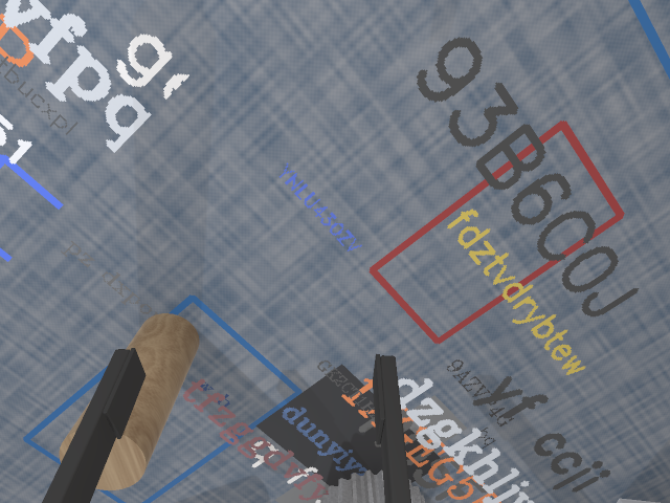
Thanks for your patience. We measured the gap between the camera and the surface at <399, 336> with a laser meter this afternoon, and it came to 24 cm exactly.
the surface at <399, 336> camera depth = 24 cm.
